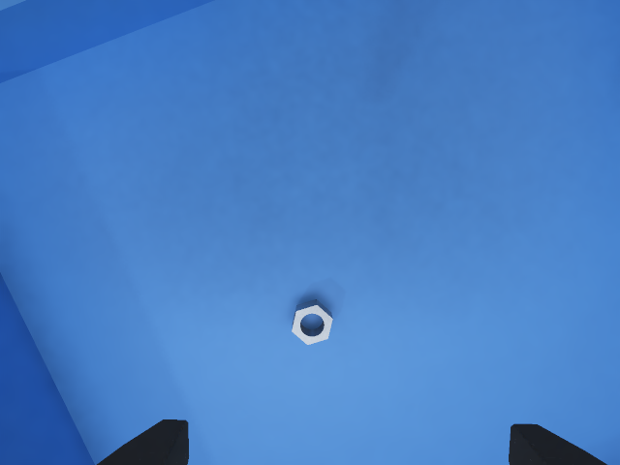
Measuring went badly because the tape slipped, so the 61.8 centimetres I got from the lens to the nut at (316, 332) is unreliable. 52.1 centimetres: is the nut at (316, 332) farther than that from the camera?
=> no
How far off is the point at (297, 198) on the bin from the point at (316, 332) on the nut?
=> about 5.9 centimetres
